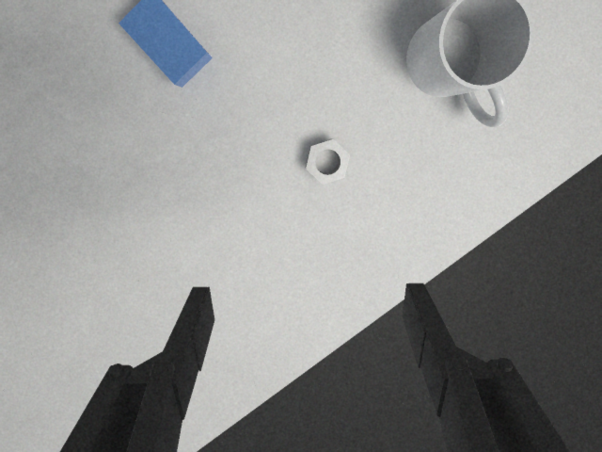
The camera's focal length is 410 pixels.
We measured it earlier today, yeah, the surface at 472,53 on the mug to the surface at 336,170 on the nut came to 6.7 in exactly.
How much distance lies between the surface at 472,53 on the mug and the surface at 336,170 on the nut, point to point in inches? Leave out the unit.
6.7
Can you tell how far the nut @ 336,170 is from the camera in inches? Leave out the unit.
15.6
